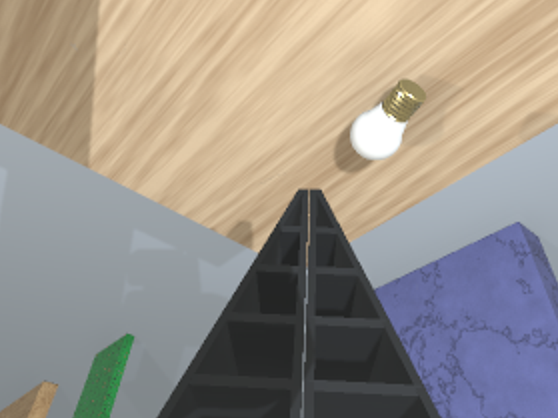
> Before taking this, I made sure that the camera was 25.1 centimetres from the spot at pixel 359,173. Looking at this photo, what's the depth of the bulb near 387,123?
19.5 centimetres.
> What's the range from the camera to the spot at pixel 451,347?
149.1 centimetres.
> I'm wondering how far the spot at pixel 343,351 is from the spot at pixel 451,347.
153.1 centimetres.
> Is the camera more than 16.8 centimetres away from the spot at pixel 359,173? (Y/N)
Y.
